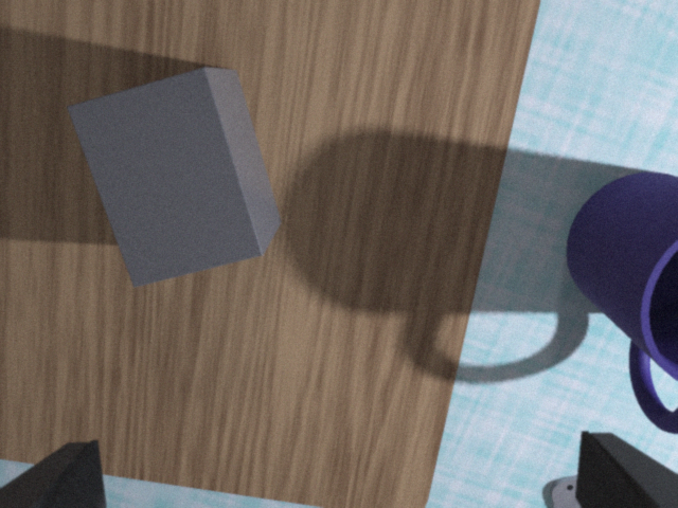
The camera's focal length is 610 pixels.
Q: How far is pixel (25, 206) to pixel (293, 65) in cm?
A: ~15.9 centimetres
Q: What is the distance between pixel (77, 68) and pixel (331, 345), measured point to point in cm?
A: ~19.2 centimetres
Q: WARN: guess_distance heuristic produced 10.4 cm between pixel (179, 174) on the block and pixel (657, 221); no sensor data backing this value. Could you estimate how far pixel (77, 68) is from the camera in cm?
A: ~30.1 centimetres
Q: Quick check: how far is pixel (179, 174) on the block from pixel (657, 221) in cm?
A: ~19.4 centimetres
